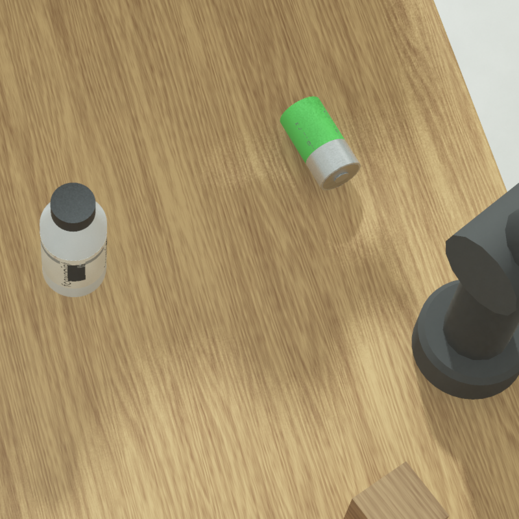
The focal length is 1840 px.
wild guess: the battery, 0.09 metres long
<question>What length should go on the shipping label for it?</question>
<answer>0.07 metres.</answer>
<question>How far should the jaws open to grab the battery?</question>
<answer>0.03 metres.</answer>
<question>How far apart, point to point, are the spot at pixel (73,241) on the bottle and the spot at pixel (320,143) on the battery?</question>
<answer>0.21 metres.</answer>
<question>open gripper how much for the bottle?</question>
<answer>0.04 metres.</answer>
